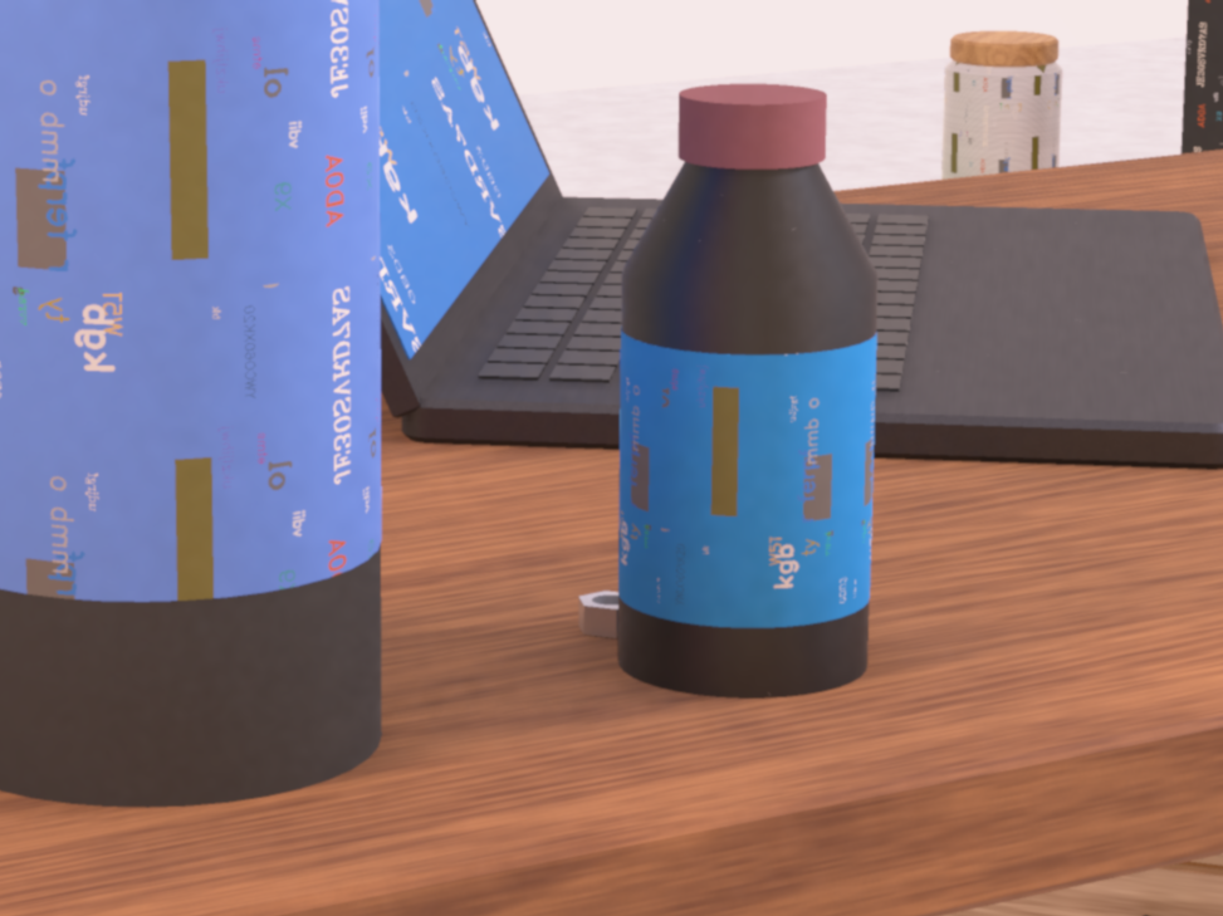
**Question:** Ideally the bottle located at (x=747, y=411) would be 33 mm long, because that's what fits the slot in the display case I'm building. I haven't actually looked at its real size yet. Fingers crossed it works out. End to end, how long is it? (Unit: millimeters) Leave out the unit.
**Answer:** 125

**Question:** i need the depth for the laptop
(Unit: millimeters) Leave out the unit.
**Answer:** 1155

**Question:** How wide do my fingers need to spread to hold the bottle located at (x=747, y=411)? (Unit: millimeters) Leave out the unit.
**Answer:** 52

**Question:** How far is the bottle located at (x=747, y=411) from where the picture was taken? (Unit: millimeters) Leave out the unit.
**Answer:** 790

